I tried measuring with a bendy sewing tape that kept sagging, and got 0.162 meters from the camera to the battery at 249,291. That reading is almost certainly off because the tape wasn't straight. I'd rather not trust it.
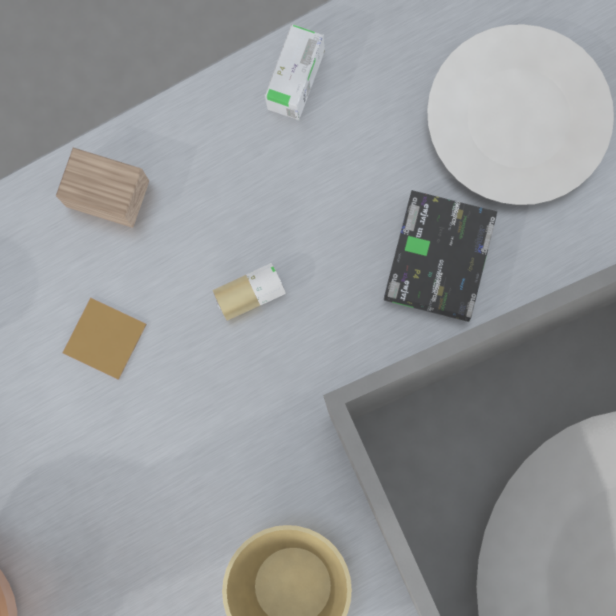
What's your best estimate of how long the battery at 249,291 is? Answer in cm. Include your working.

Distance ~ 108.2 cm
Endpoints: (217, 306), (278, 278)
Apparent size = sqrt((278 - 217)**2 + (306 - 278)**2) = 67 px
Focal length ~ 1440 px
Actual size = distance * apparent size / focal length = 108.2 * 67 / 1440 = 5.0 cm
